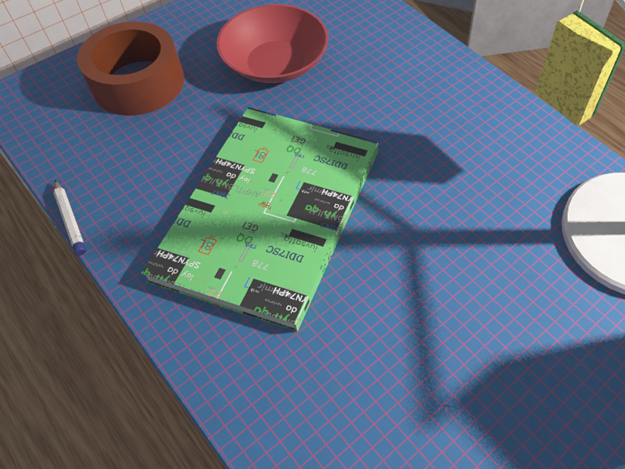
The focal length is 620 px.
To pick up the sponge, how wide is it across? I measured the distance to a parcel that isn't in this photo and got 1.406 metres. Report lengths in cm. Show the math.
Depth ~ 55.1 cm
Endpoints: (546, 55), (609, 82)
Span in pixels = sqrt((609 - 546)**2 + (82 - 55)**2) = 69 px
Actual span = depth * span in pixels / focal length = 55.1 * 69 / 620 = 6.1 cm
